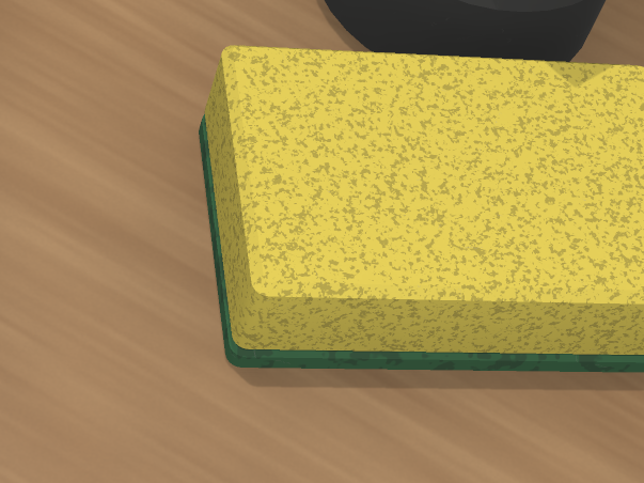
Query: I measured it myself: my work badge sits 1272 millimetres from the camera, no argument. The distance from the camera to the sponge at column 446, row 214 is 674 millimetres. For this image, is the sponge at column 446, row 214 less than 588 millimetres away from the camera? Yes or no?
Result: no
